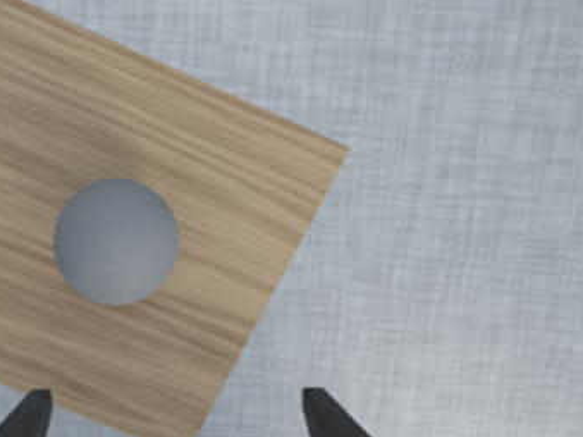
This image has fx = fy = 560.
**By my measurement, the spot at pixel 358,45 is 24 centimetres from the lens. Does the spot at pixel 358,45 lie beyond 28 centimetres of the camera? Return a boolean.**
false

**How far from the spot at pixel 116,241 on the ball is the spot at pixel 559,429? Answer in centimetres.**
approximately 24 centimetres

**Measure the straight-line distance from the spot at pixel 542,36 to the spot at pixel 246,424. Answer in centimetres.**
approximately 22 centimetres

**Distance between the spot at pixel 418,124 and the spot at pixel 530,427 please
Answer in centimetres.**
approximately 16 centimetres

